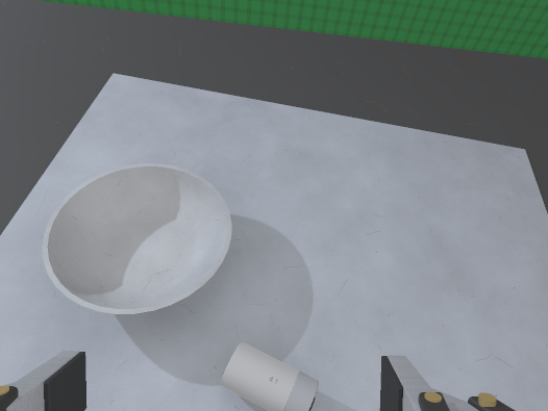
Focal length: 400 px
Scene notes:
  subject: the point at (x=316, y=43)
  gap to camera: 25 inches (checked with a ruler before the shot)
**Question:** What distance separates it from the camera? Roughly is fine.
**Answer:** 25 inches

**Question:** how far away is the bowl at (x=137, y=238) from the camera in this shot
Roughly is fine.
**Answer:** 15 inches

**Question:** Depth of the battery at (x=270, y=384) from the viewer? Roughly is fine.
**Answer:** 11 inches

